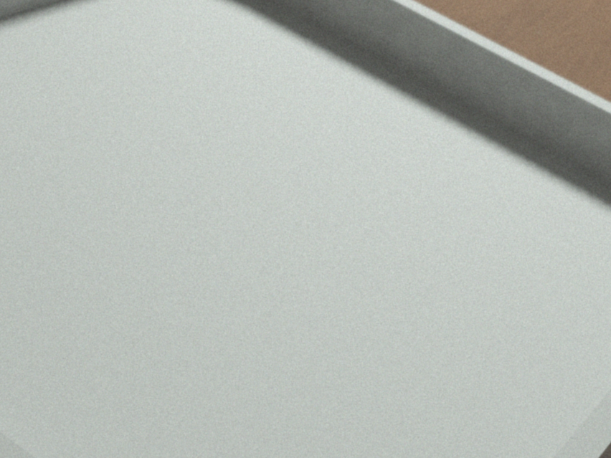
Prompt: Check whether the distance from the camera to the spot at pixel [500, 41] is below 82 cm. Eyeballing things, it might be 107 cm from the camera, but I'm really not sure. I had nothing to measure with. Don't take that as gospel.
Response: yes

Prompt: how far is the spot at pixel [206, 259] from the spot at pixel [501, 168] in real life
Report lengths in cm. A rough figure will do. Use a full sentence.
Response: The distance from the spot at pixel [501, 168] to the spot at pixel [206, 259] is 12 cm.

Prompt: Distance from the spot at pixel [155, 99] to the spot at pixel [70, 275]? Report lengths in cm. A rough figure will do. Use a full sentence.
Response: Measured point to point, the spot at pixel [70, 275] and the spot at pixel [155, 99] are 9 cm apart.

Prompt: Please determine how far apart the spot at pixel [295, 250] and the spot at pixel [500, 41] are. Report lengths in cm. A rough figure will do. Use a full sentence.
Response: The 3D distance between the spot at pixel [295, 250] and the spot at pixel [500, 41] comes to 19 cm.

